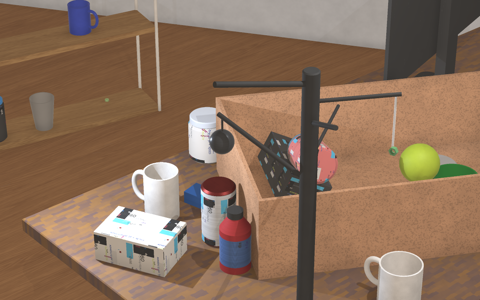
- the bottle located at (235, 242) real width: 0.06 m.
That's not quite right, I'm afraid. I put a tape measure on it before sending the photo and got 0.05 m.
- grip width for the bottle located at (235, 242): 0.05 m.
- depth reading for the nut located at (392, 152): 1.7 m.
